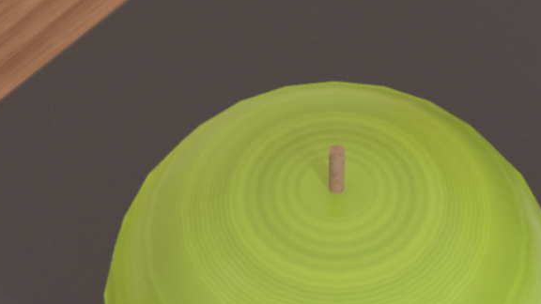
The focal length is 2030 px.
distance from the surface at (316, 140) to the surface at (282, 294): 29 mm
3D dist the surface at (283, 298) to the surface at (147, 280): 26 mm
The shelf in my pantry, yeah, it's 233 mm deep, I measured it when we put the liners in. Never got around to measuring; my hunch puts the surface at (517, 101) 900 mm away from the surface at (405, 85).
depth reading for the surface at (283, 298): 320 mm
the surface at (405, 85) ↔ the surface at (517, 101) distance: 24 mm
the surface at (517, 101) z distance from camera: 432 mm
